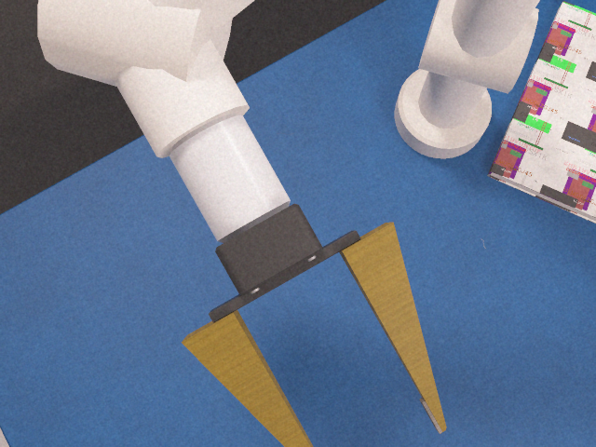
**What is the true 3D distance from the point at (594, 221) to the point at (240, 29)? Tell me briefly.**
Just about 649 millimeters.

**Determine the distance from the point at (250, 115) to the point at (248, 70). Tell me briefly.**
It's about 528 millimeters.

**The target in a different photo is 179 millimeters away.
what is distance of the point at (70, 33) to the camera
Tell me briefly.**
Depth: 367 millimeters.

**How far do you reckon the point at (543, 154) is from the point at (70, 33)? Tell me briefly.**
approx 546 millimeters

